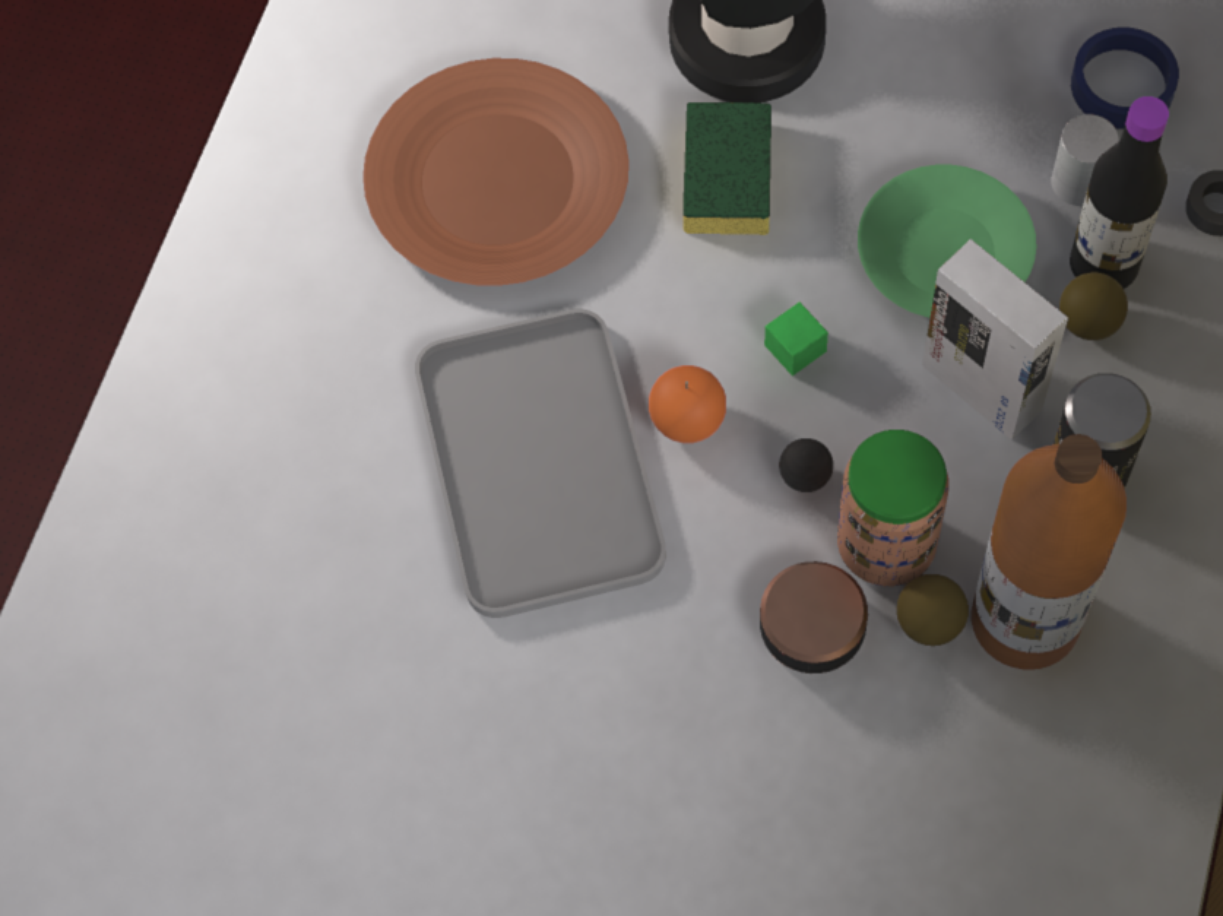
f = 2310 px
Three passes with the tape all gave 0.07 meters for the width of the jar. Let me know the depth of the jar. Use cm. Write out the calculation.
Physical span: about 7.0 cm, as given
Endpoints: (843, 499), (943, 516)
Span in pixels = sqrt((943 - 843)^2 + (516 - 499)^2) = 101 px
Distance = focal length * physical span / span in pixels = 2310 * 7.0 / 101 = 160.1 cm
